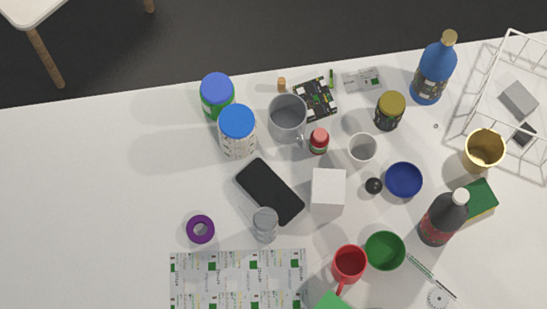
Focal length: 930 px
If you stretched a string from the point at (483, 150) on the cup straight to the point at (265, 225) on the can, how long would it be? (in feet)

1.8

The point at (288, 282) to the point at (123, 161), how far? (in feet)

1.5

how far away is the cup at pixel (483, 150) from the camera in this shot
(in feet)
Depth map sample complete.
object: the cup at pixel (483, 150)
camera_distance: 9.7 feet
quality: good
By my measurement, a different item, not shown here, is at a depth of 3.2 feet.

9.7

